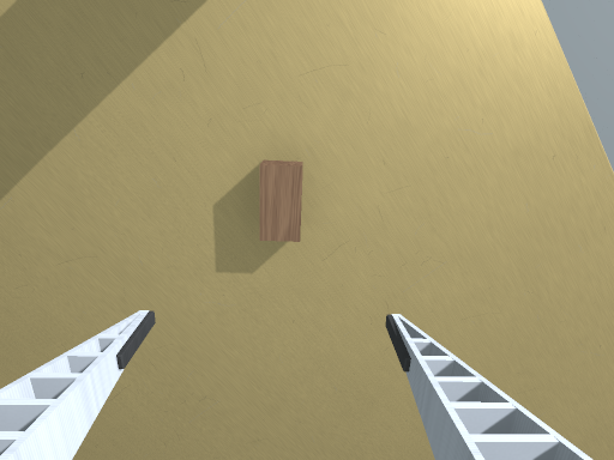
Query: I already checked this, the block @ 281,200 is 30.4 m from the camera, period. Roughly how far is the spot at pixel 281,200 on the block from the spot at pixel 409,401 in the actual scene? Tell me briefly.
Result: Around 29.6 centimetres, point to point.
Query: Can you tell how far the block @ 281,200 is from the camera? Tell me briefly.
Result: That 30.4 m doesn't fit this picture. I'd estimate 30.4 centimetres.
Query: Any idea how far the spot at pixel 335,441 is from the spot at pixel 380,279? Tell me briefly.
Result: The distance is about 22.8 centimetres.
